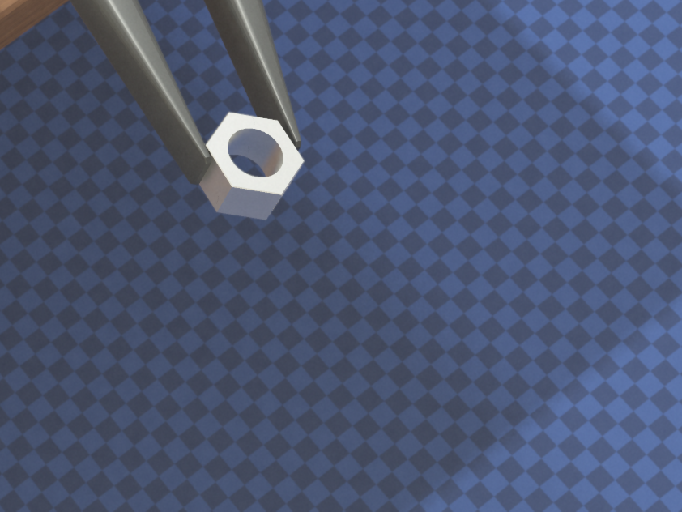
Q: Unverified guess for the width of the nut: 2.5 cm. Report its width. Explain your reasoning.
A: Distance: about 75.6 cm
Edges: (209, 141), (284, 191)
Apparent span = sqrt((284 - 209)^2 + (191 - 141)^2) = 90 px
Focal length: about 2150 px
Real span = distance * apparent span / focal length = 75.6 * 90 / 2150 = 3.2 cm
